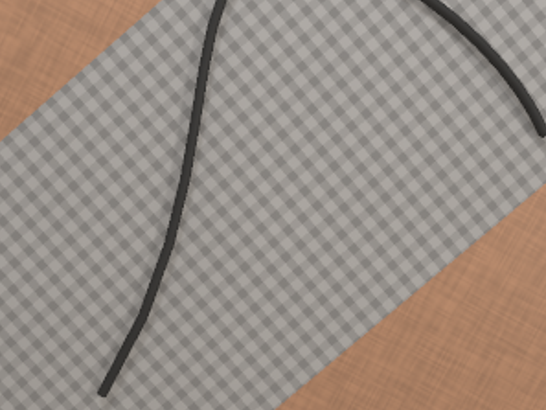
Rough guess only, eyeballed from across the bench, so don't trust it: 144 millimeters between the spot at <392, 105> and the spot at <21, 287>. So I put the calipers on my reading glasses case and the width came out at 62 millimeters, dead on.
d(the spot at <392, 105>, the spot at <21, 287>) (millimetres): 264
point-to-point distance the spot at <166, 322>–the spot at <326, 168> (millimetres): 143
